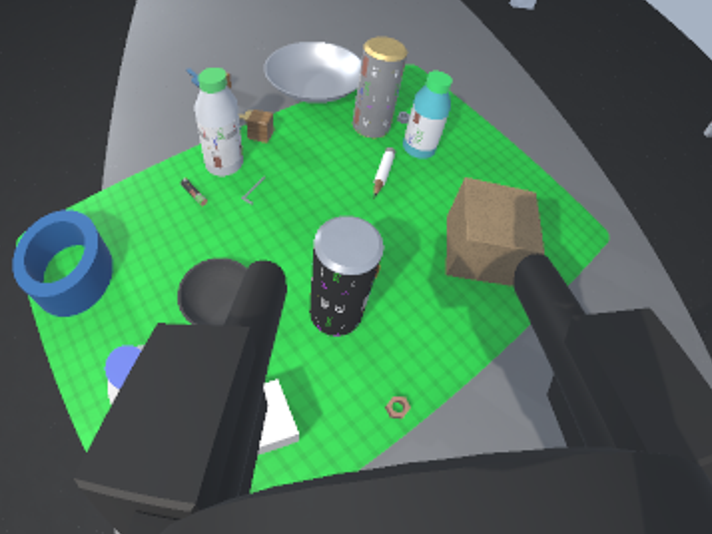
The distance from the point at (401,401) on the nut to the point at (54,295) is 0.35 m.
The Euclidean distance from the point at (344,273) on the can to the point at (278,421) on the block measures 0.13 m.
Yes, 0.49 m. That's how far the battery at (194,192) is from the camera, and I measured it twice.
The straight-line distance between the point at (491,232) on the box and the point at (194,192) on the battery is 0.34 m.
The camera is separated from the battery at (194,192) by 0.49 m.
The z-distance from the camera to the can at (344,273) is 0.32 m.
